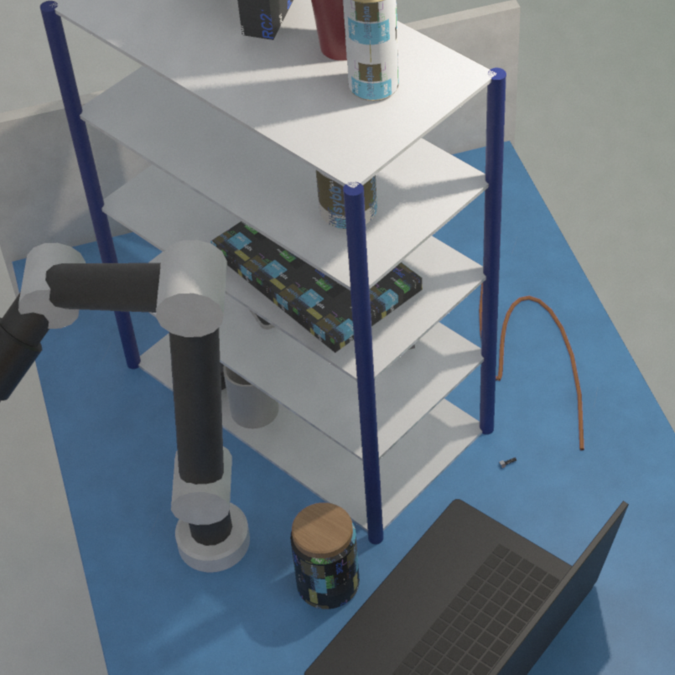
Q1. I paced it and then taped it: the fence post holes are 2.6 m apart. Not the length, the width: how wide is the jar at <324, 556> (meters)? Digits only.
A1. 0.08

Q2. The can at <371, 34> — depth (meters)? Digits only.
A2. 1.55

